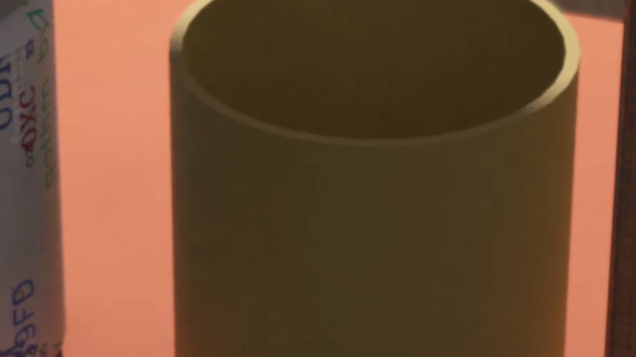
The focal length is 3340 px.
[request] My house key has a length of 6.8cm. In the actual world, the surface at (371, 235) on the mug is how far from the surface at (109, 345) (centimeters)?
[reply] 10.4cm
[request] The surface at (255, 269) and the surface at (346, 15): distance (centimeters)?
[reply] 8.5cm
